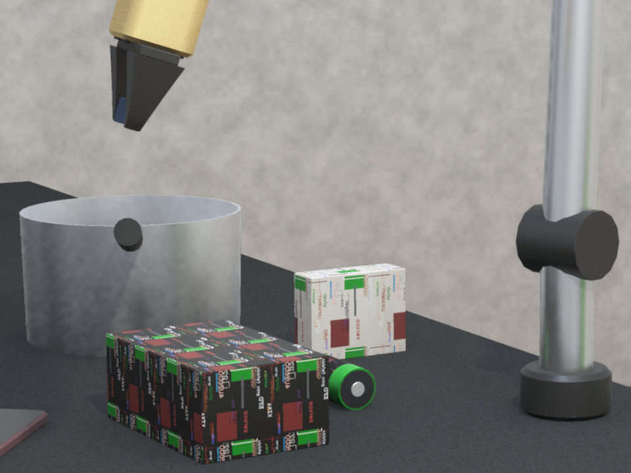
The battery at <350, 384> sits 1.514 meters from the camera.
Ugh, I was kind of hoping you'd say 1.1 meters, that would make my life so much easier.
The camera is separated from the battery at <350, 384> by 1.514 meters.
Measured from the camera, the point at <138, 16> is 1.146 meters away.
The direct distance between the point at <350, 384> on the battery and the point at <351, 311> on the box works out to 0.189 meters.
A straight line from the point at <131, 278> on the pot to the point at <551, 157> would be 0.418 meters long.
